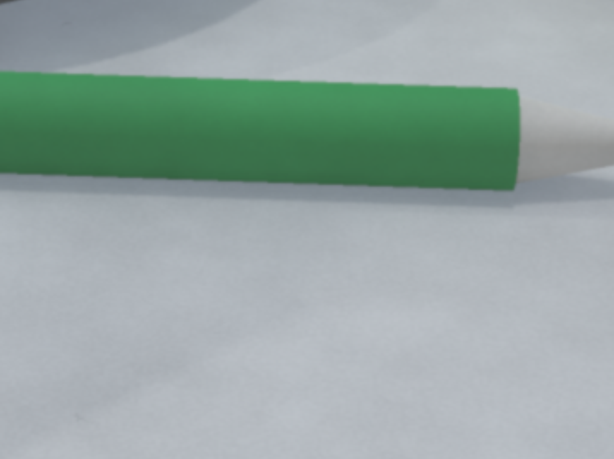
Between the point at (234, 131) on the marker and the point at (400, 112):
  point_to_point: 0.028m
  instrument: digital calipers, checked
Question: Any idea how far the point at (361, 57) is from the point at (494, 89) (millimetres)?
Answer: 63 mm

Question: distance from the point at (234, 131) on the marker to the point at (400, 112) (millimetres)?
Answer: 28 mm

